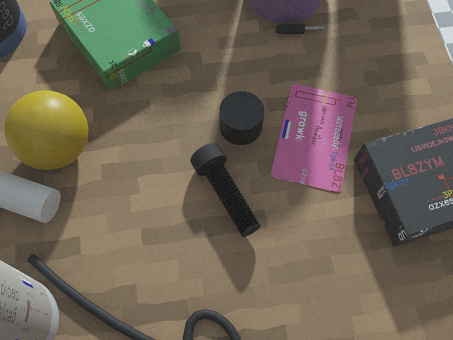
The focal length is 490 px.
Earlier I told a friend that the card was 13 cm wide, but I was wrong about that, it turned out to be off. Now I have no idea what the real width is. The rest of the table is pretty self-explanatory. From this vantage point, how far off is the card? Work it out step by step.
Physical span ≈ 5.4 cm
Edges: (281, 130), (348, 145)
Span in pixels = sqrt((348 - 281)^2 + (145 - 130)^2) = 69 px
Distance = focal length * physical span / span in pixels = 490 * 5.4 / 69 = 38.3 cm
